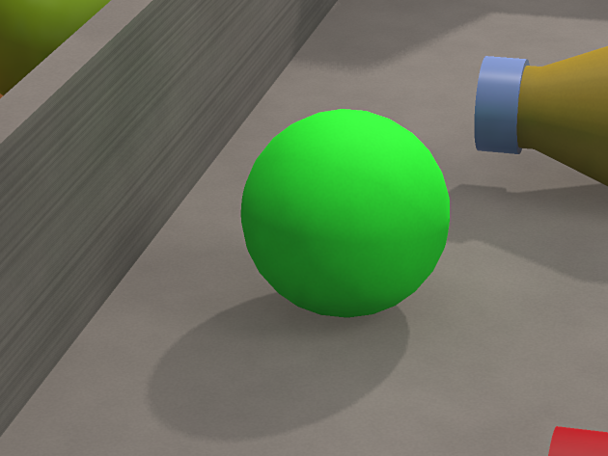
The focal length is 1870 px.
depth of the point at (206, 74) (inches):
23.5
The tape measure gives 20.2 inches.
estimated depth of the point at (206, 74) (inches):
20.2
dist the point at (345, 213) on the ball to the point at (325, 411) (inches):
1.7
